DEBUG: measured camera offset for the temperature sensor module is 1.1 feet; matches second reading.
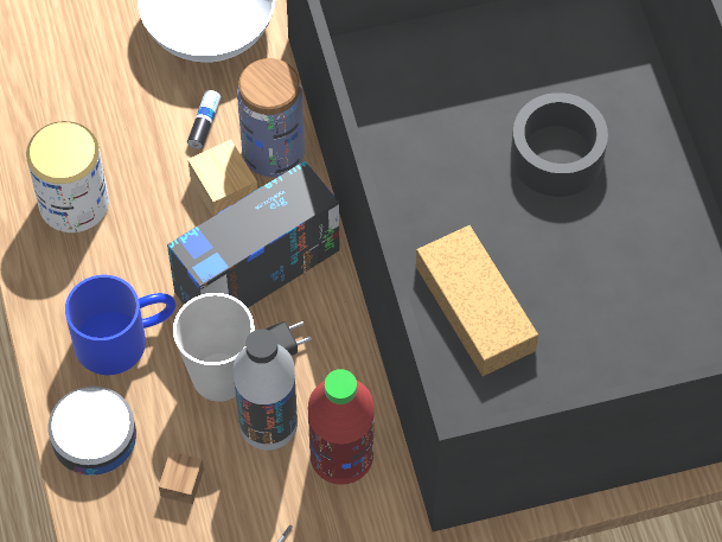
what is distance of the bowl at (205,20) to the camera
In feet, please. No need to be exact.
8

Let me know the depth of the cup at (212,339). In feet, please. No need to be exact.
7

